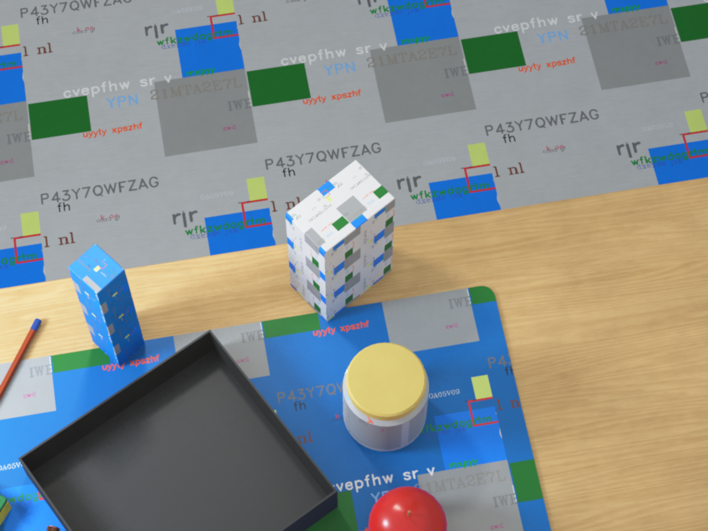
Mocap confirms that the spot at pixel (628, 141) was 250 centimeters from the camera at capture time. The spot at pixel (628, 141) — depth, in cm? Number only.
250
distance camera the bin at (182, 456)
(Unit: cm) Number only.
155
